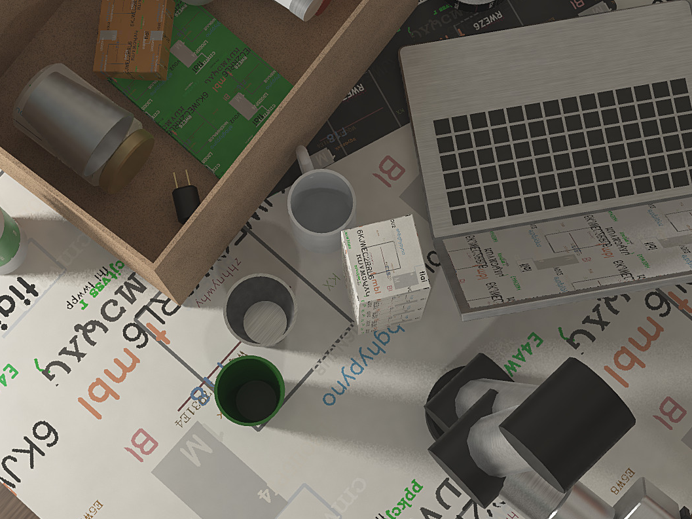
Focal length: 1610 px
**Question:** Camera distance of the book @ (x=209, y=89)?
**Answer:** 164 cm

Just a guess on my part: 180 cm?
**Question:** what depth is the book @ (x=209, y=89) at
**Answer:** 164 cm

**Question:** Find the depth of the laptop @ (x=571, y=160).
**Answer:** 164 cm

